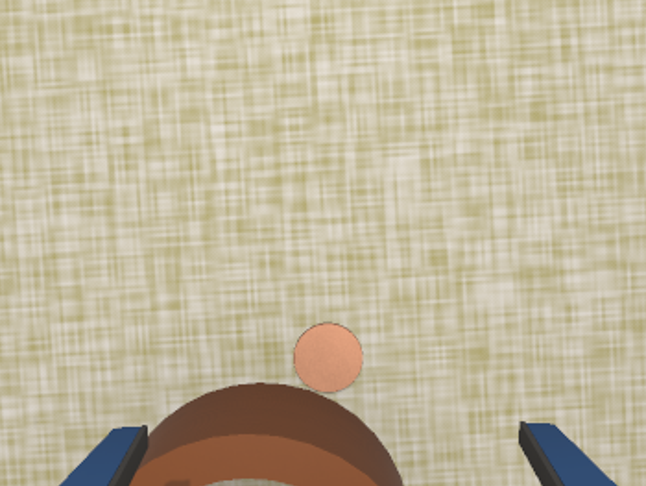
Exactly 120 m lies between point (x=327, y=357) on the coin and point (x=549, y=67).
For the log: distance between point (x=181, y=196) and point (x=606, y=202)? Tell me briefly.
Approximately 141 mm.

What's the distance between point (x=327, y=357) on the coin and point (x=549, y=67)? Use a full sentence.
About 120 mm, going by the photo. Is 120 m a typo?

